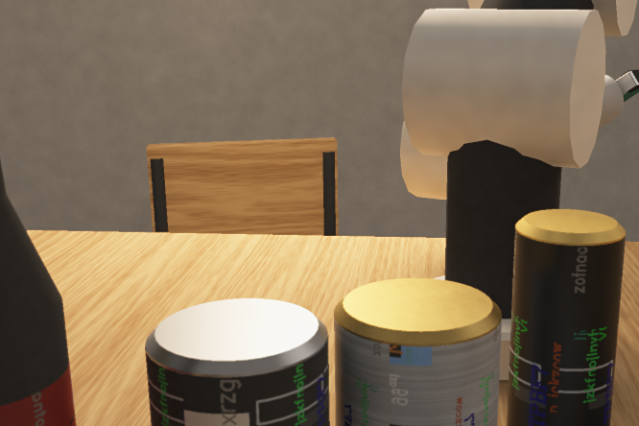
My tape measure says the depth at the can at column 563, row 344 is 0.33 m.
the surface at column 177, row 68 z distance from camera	2.724 m
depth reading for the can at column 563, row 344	0.33 m
